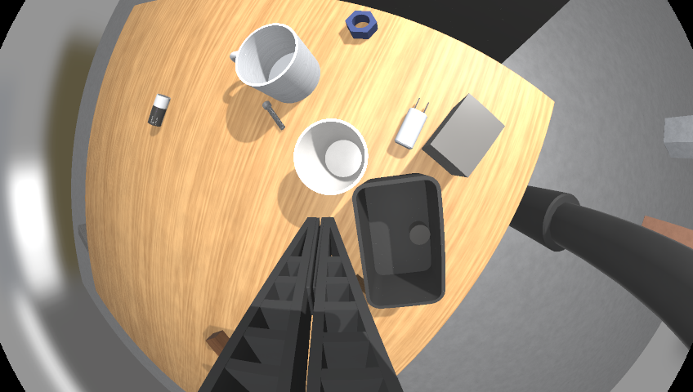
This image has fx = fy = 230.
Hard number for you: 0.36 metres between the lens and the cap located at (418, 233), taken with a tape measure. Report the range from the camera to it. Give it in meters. You said it's 0.36 metres.
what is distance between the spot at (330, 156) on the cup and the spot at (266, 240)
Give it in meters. Straight line: 0.214 metres.
